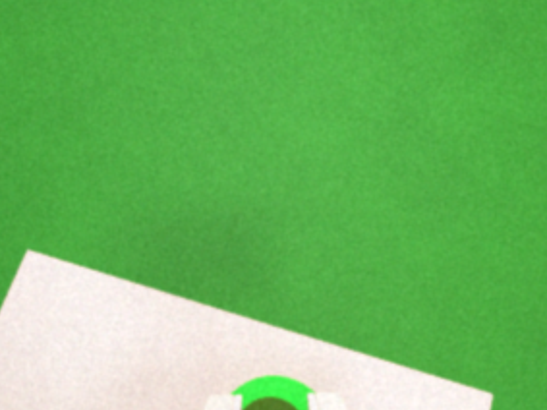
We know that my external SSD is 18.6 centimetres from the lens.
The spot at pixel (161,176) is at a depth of 47.3 centimetres.
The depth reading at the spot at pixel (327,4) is 52.9 centimetres.
